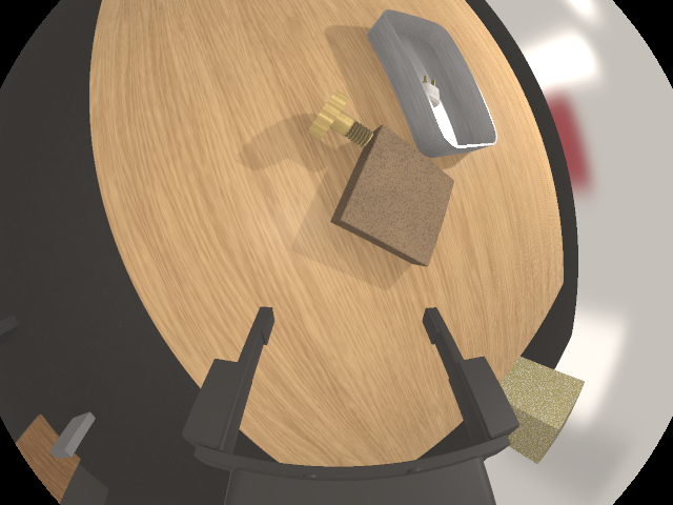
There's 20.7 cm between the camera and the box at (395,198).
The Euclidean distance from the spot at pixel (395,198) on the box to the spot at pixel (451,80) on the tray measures 25.3 cm.
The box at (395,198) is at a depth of 20.7 cm.
